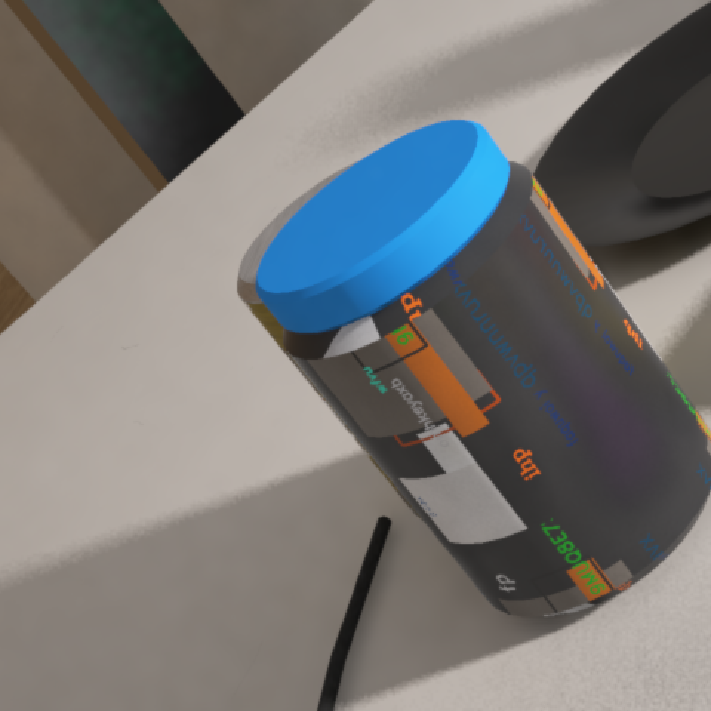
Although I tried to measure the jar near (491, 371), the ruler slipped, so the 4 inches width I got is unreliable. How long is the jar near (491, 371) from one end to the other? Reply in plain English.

Around 5.9 inches, longest side.

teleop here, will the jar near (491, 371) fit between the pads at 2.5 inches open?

No.

